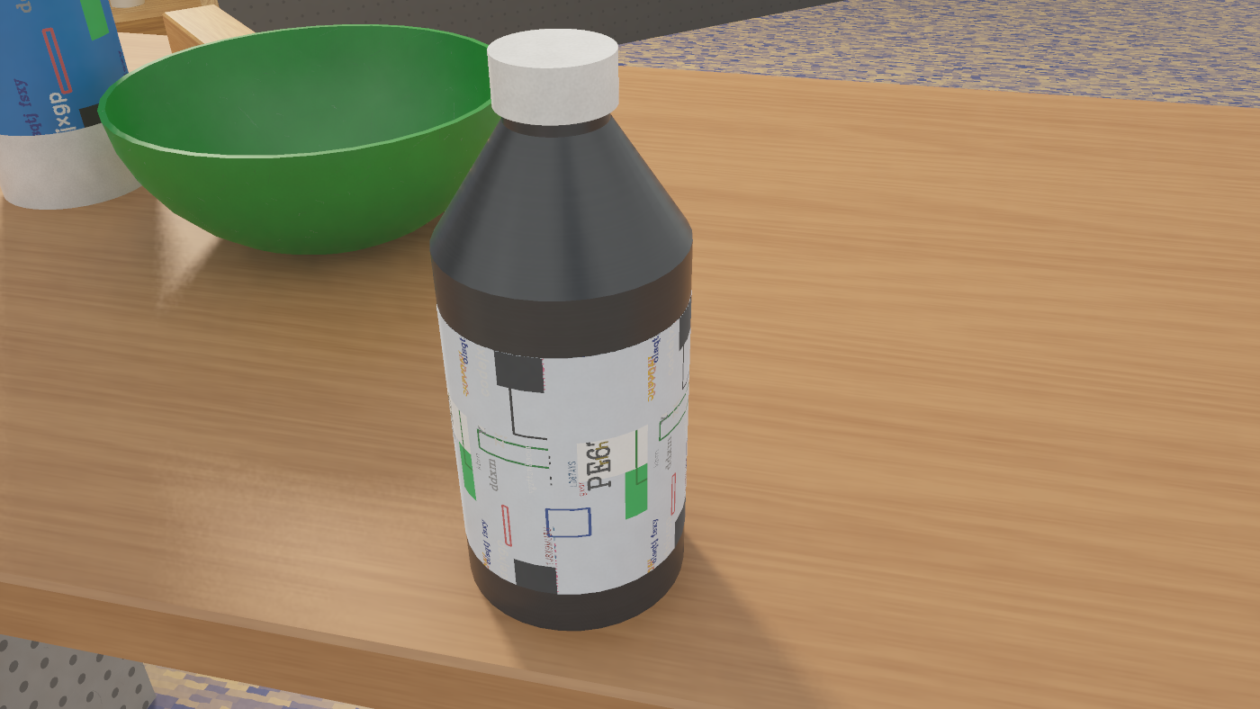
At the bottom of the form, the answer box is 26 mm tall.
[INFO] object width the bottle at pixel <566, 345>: 63 mm.
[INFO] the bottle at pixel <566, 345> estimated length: 163 mm.
